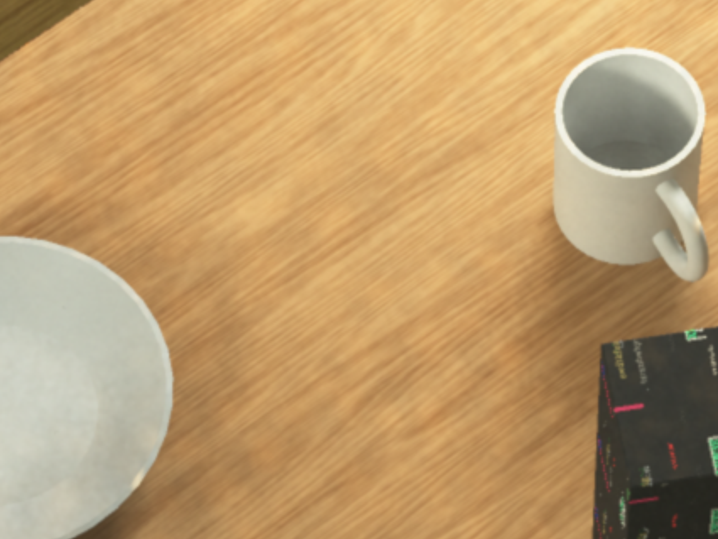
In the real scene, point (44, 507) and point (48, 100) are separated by 22 centimeters, point to point.
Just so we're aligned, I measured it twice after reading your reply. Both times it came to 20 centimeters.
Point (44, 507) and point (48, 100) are 20 centimeters apart.
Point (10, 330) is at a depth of 169 centimeters.
